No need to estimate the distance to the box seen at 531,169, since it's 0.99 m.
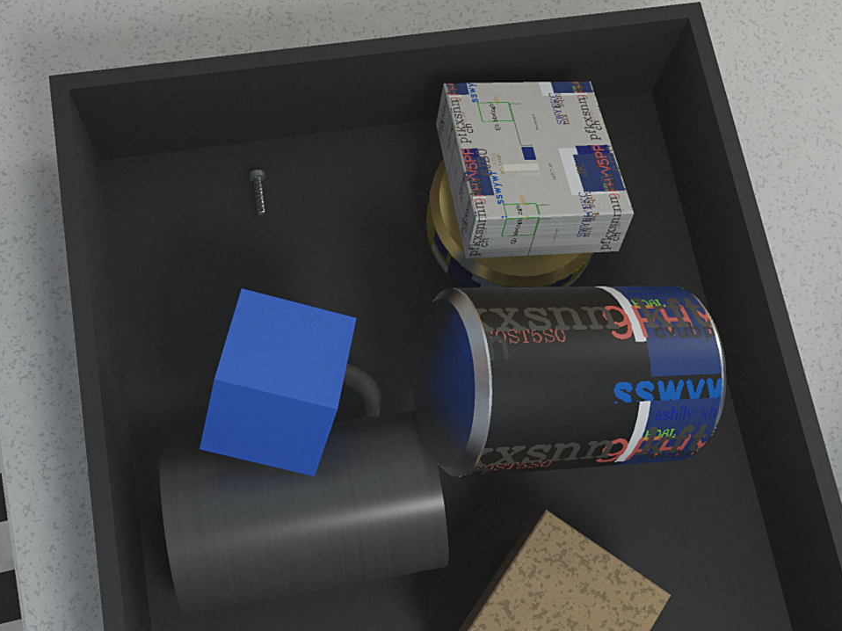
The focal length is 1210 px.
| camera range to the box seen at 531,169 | 0.99 m |
